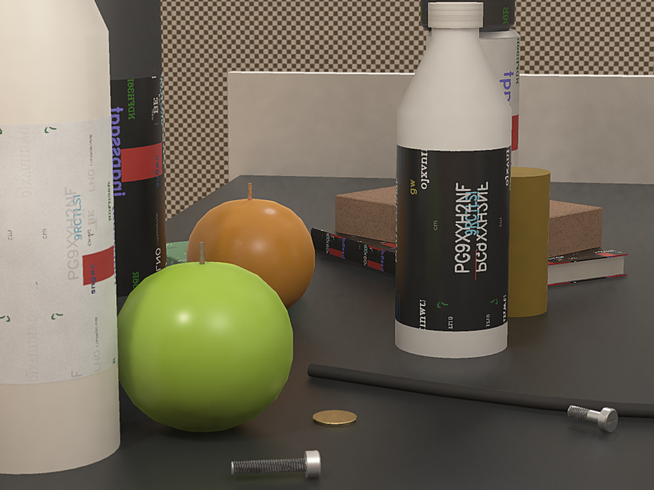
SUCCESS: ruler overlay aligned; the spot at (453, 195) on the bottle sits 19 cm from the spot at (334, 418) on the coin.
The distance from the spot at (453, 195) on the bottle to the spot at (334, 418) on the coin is 19 cm.
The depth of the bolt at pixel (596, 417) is 83.1 cm.
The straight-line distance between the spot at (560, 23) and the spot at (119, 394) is 296.6 cm.
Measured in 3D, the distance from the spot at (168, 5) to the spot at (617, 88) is 231.2 cm.
